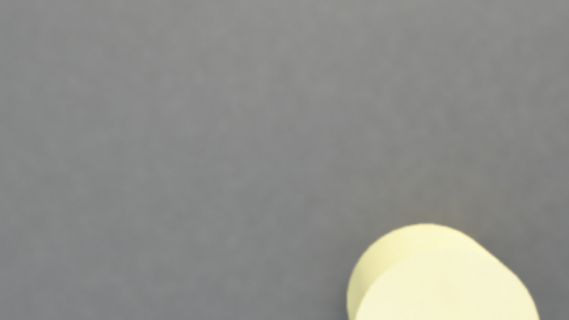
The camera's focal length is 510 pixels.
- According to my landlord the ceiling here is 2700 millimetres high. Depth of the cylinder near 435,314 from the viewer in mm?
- Approximately 167 millimetres.
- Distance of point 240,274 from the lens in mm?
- Approximately 206 millimetres.
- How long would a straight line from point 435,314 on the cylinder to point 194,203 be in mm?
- Approximately 99 millimetres.
